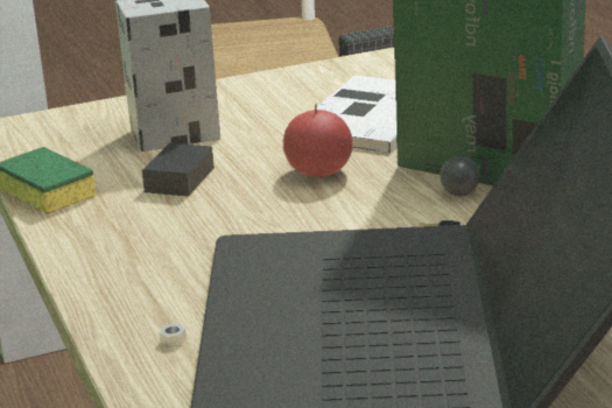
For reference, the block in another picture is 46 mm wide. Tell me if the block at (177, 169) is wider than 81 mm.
no
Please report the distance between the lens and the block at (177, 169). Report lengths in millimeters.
The block at (177, 169) sits 1450 mm from the camera.
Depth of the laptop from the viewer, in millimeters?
The z-distance from the camera to the laptop is 1218 mm.
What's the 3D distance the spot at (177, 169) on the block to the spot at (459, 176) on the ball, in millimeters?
Measured point to point, the spot at (177, 169) on the block and the spot at (459, 176) on the ball are 285 mm apart.
